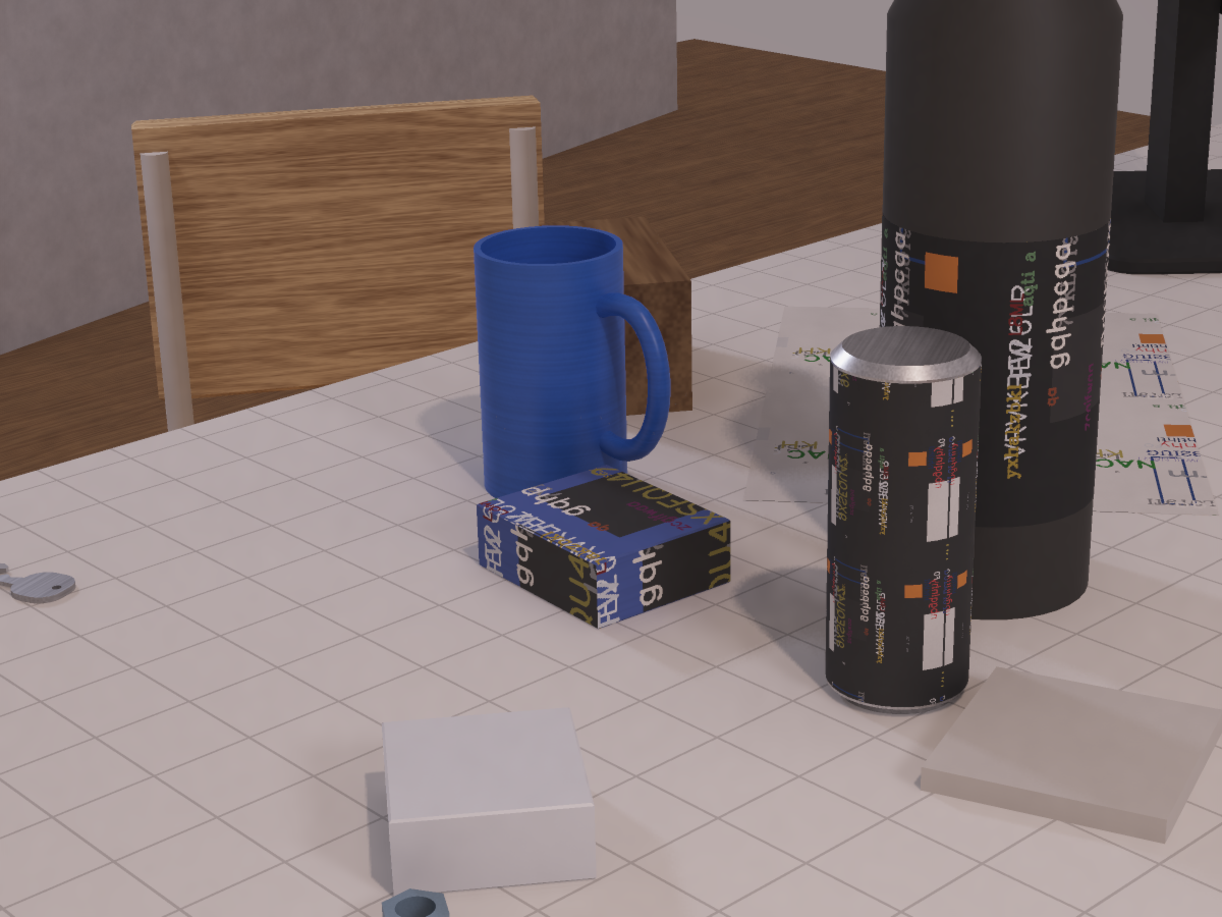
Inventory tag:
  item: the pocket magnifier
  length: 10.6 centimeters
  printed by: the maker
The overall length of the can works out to 14 centimeters.
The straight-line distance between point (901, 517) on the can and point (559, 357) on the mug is 24.2 centimeters.
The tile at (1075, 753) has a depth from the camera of 75.4 centimeters.
